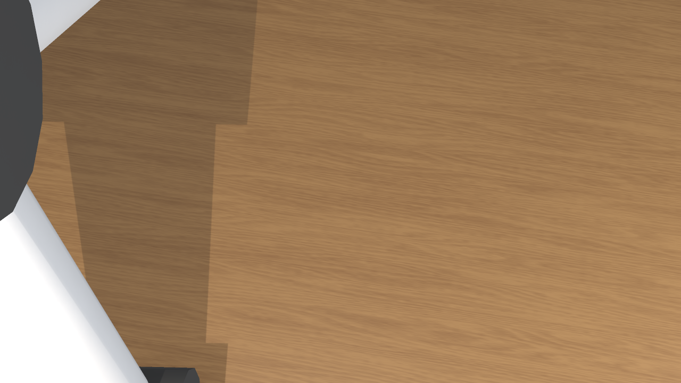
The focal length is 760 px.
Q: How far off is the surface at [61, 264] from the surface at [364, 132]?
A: 49 centimetres
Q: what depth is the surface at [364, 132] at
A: 81 centimetres
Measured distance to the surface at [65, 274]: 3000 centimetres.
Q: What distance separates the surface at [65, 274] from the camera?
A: I think there's been a mix-up: it looks like 36 centimetres, not 3000 centimetres.
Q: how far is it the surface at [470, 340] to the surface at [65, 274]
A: 45.6 centimetres
